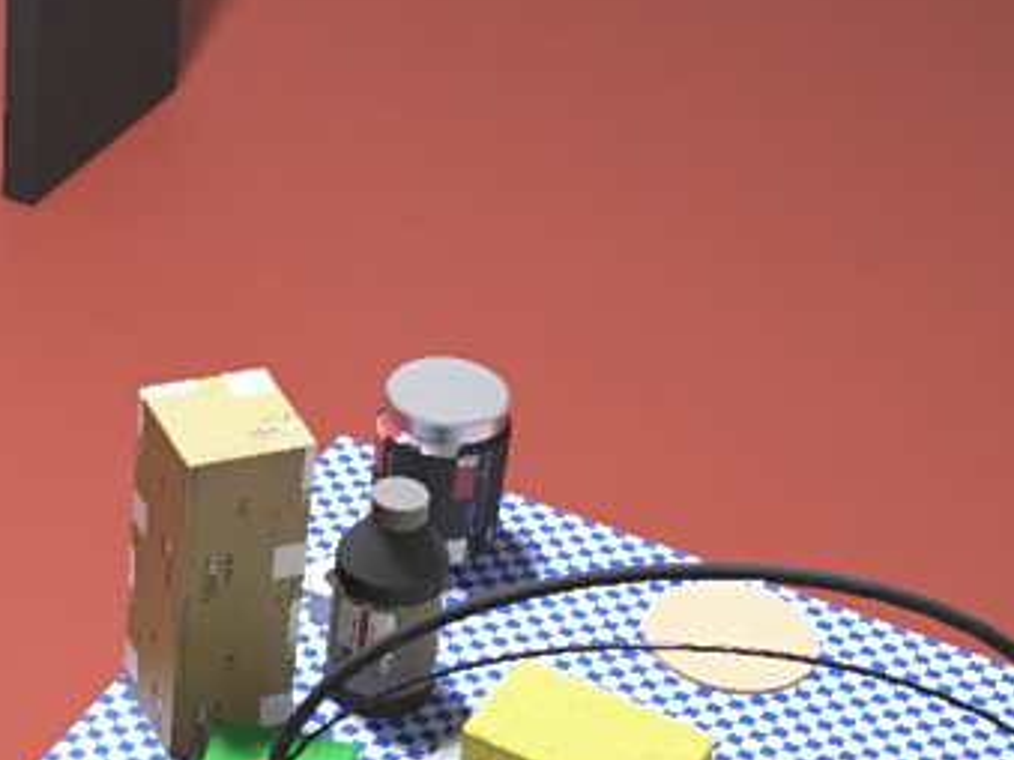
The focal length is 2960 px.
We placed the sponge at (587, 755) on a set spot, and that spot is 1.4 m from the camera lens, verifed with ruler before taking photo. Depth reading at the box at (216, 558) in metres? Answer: 1.37
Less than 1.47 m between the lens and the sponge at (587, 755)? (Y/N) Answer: Y
